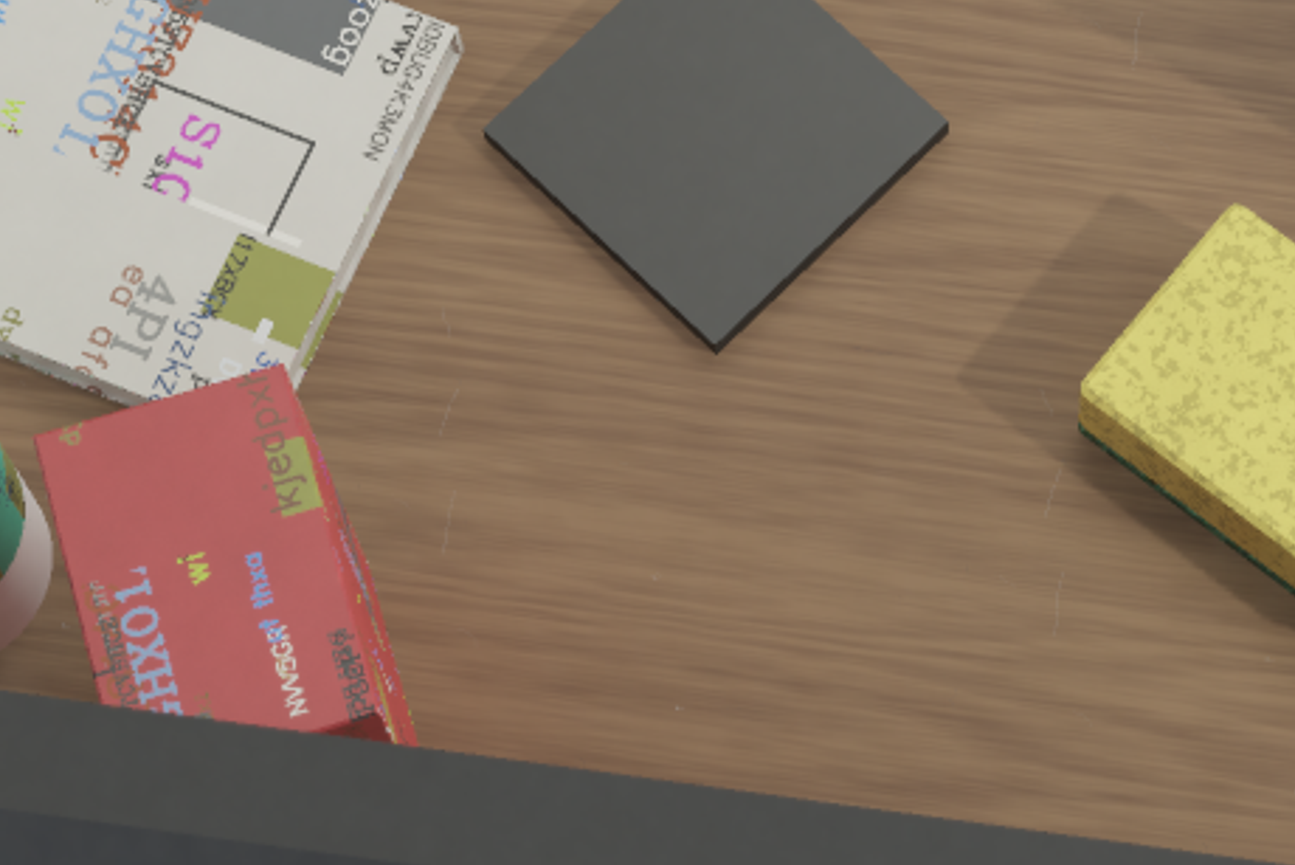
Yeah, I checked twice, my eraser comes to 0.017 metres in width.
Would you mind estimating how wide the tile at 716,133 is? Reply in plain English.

I'd put it at 0.09 metres.

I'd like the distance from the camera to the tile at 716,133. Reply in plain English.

Maybe 1.32 metres.

